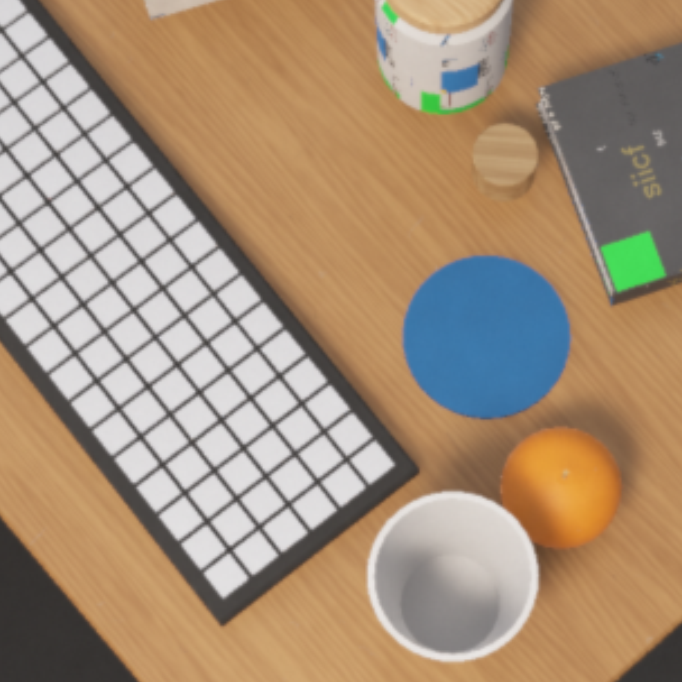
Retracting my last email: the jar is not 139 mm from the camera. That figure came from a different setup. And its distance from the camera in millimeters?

1151

